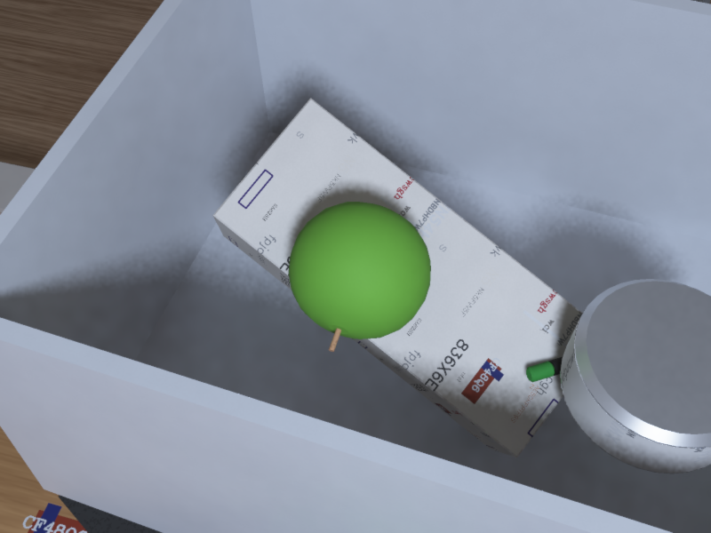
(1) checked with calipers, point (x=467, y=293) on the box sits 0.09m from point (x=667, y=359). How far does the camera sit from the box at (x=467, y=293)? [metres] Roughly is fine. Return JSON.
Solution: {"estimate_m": 0.43}
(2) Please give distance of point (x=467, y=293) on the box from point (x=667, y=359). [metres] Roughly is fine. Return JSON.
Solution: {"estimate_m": 0.09}
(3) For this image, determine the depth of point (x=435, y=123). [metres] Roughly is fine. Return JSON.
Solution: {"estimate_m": 0.58}
